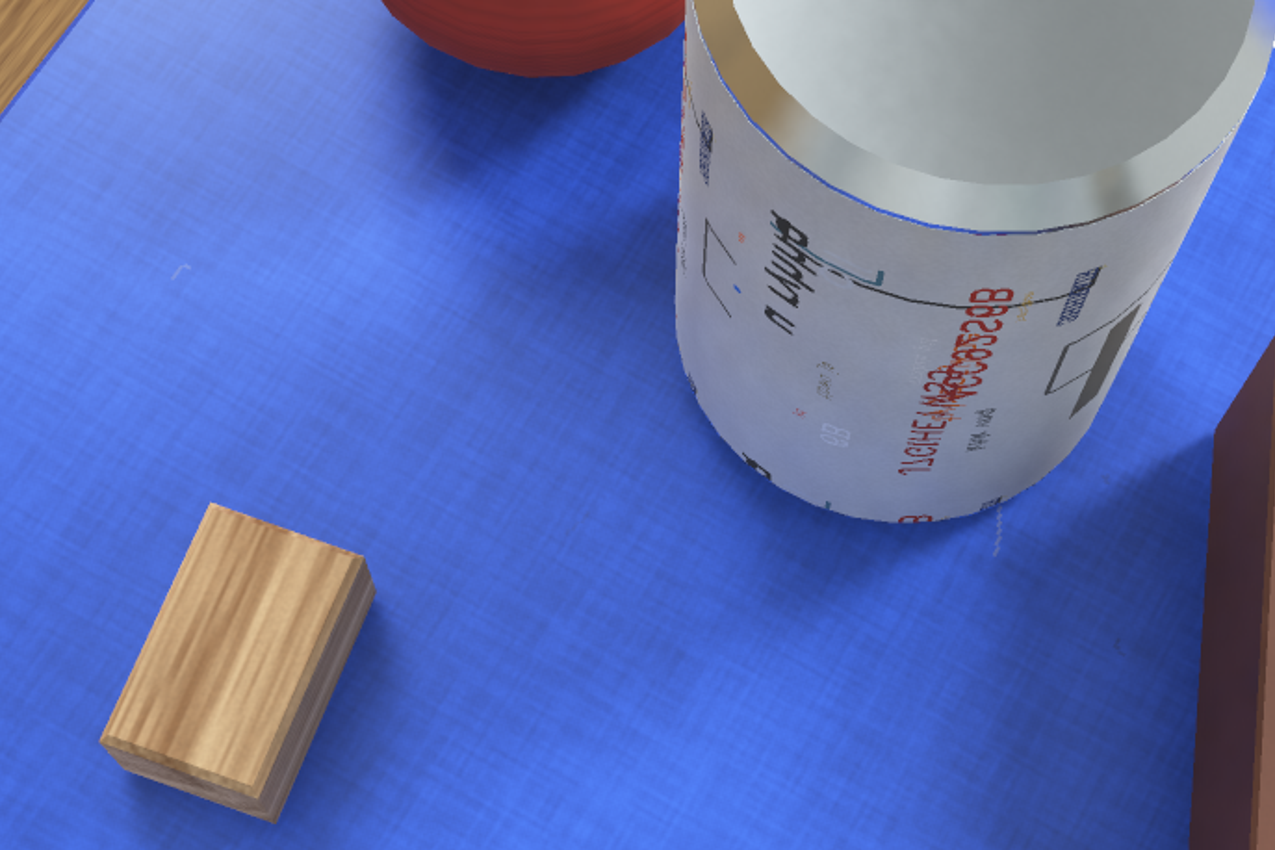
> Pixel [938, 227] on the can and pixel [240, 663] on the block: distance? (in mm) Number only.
131
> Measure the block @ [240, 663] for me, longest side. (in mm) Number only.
41
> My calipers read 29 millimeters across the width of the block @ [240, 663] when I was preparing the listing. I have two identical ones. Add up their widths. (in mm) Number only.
58
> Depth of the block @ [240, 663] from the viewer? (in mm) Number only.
341
